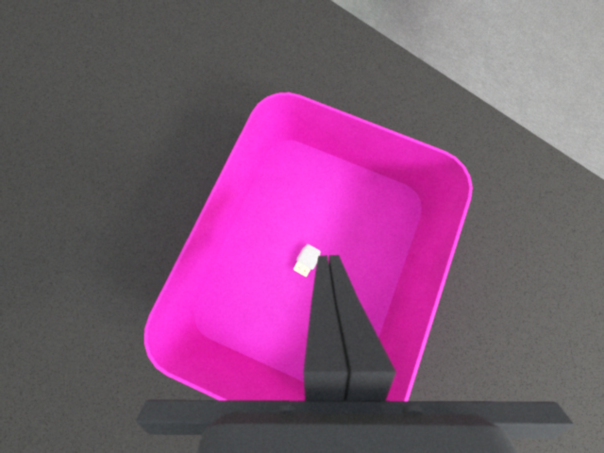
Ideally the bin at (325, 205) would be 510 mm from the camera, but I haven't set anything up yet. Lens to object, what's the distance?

244 mm.

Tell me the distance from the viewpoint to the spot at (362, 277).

233 mm.

